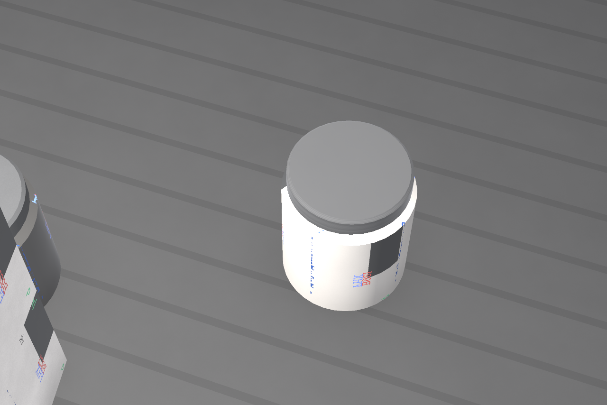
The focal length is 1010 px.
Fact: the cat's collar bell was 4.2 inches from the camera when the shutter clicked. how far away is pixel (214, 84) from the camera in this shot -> 30.7 inches
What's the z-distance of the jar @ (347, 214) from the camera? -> 23 inches
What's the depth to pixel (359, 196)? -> 23.3 inches
